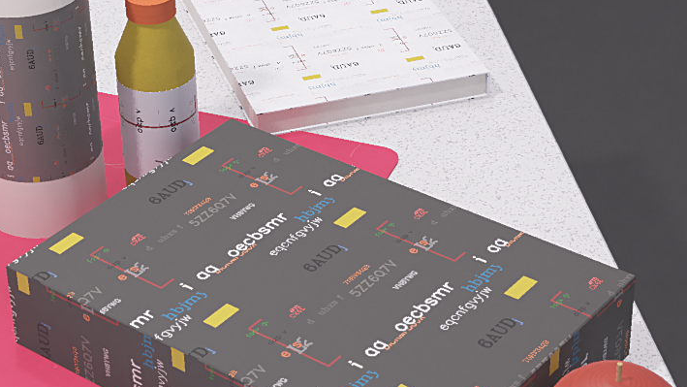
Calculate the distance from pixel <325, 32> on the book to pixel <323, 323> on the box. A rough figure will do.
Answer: It comes to 0.38 m.
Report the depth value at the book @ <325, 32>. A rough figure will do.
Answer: The depth is 1.29 m.
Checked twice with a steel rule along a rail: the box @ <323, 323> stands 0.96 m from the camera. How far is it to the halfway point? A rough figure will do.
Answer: It works out to 0.48 m.
